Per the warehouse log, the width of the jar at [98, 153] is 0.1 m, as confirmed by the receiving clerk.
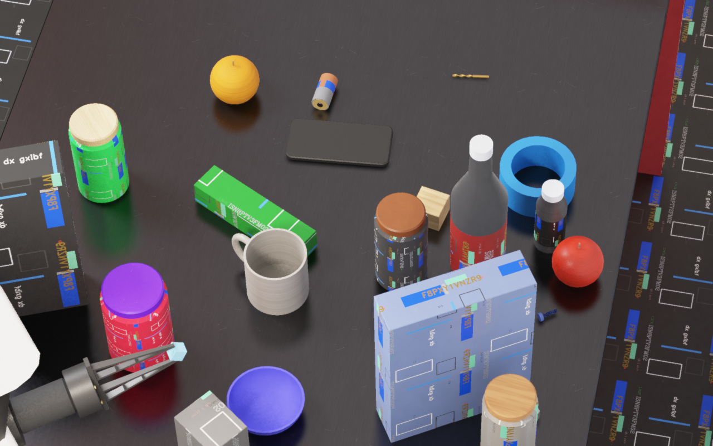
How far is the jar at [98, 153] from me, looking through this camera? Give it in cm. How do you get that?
Actual size = 10.0 cm (given)
Endpoints: (73, 157), (123, 148)
Apparent size = sqrt((123 - 73)^2 + (157 - 148)^2) = 51 px
Focal length: about 2470 px
Distance from the camera = focal length * actual size / apparent size = 2470 * 10.0 / 51 = 484.3 cm
